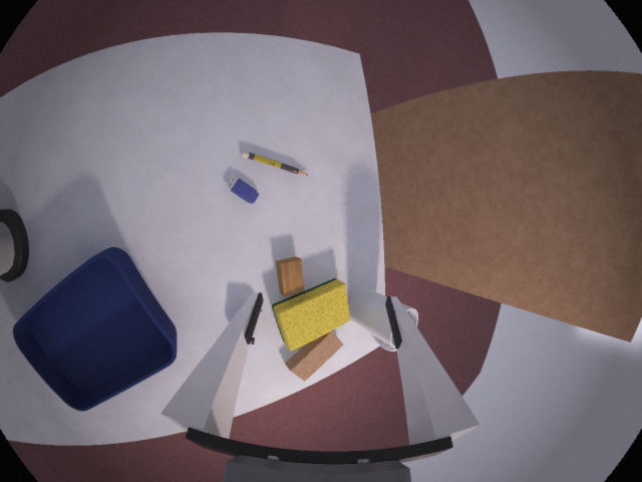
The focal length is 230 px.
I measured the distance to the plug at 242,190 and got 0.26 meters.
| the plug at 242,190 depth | 0.26 meters |
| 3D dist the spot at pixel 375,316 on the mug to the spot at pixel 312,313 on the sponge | 0.1 meters |
